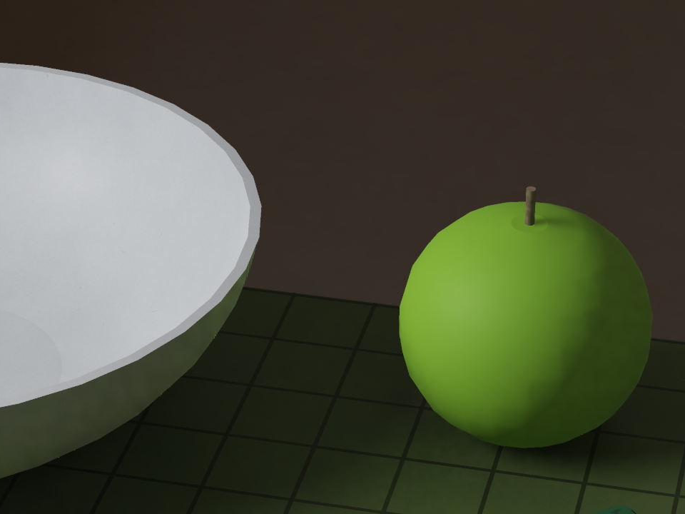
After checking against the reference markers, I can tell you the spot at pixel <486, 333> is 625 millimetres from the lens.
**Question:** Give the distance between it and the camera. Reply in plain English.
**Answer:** The z-distance from the camera to the spot at pixel <486, 333> is 625 millimetres.

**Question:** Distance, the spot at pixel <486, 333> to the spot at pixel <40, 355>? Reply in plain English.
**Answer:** The direct distance between the spot at pixel <486, 333> and the spot at pixel <40, 355> works out to 138 millimetres.

